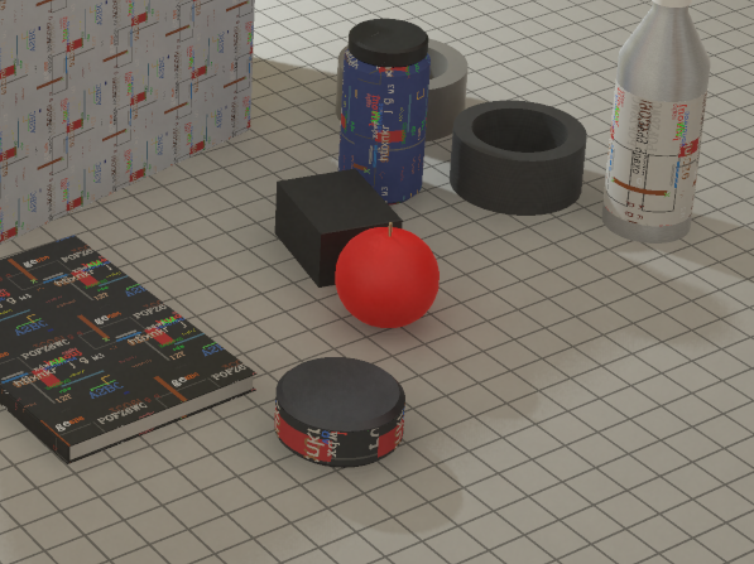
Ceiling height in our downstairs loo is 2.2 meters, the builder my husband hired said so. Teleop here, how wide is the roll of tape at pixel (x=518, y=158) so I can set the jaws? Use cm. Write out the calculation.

Distance ≈ 184.6 cm
Endpoints: (451, 152), (584, 163)
Size in the image = √((584 - 451)² + (163 - 152)²) = 133 px
Focal length ≈ 2360 px
True size = distance · size in the image / focal length = 184.6 · 133 / 2360 = 10.4 cm
